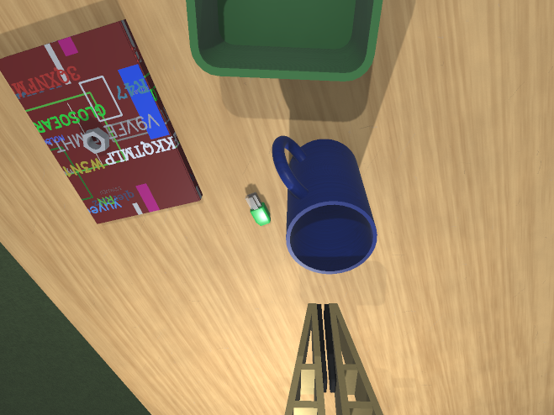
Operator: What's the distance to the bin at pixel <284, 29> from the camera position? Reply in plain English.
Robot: That's 32.6 cm.
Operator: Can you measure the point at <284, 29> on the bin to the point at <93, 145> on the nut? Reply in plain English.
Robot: Roughly 20.1 cm.
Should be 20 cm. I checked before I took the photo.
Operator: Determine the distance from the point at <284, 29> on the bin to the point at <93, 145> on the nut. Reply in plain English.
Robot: I get 20 cm.
